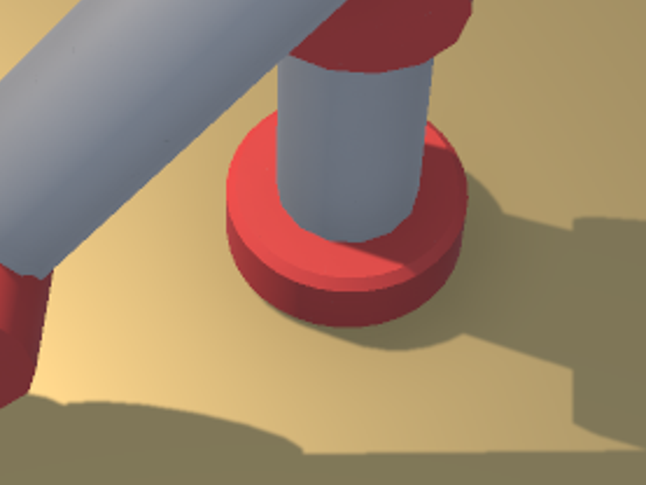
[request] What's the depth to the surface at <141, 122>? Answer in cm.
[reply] ~62.4cm
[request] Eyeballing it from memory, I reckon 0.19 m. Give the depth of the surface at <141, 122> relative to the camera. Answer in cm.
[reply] ~62.4cm
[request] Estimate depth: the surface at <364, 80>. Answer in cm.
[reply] ~72.4cm
